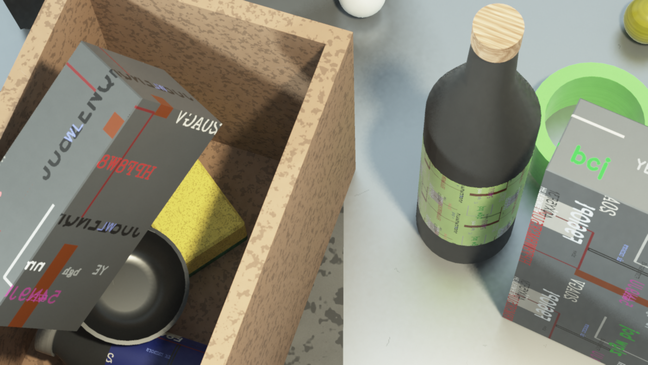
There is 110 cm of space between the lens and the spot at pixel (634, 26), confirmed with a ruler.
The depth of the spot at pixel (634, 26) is 110 cm.
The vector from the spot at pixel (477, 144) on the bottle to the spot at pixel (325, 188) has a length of 14 cm.
